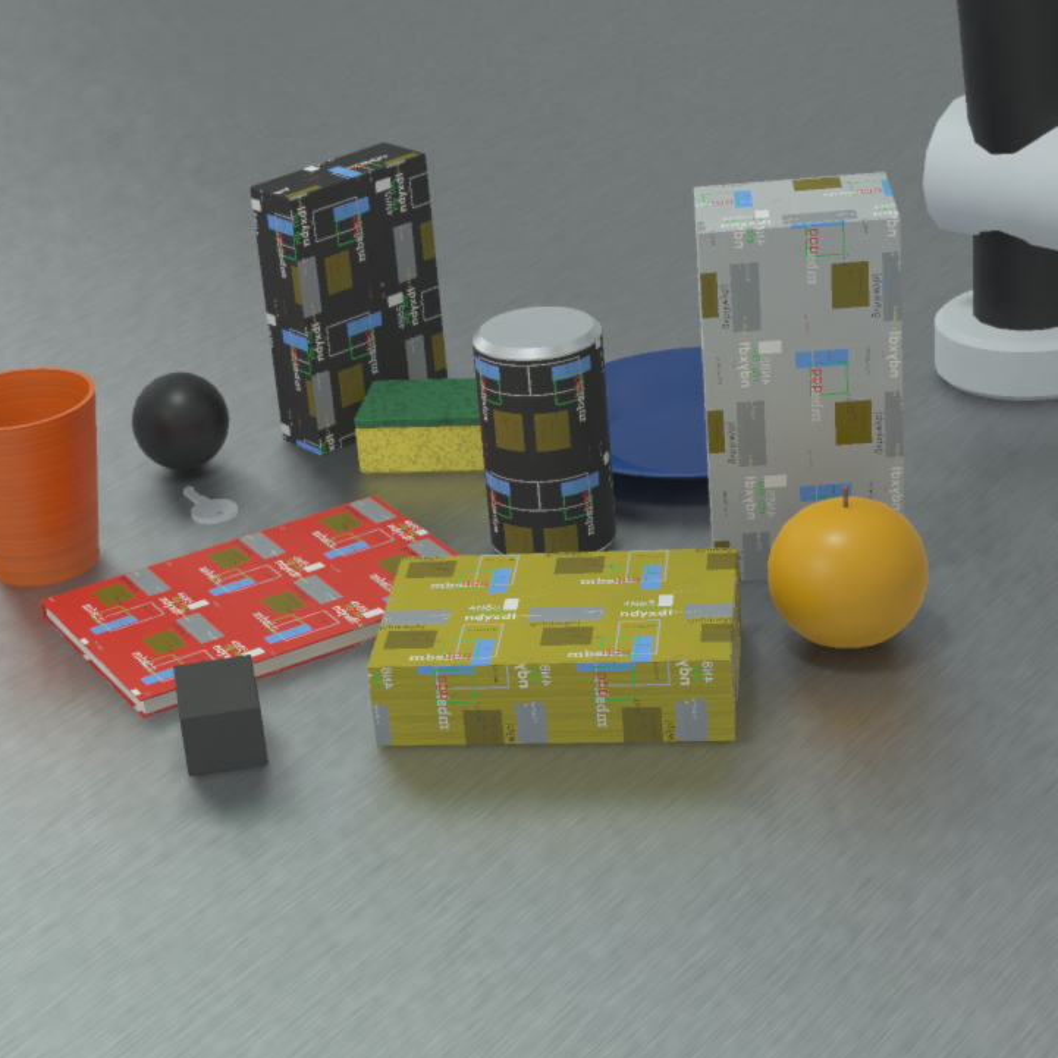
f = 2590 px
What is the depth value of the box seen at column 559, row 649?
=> Approx. 117.7 cm.
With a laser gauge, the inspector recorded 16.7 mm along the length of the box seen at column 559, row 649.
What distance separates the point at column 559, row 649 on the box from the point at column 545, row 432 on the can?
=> Approx. 17.2 cm.
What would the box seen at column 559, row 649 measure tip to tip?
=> Roughly 16.7 cm. The 16.7 mm figure must have the wrong number or unit.
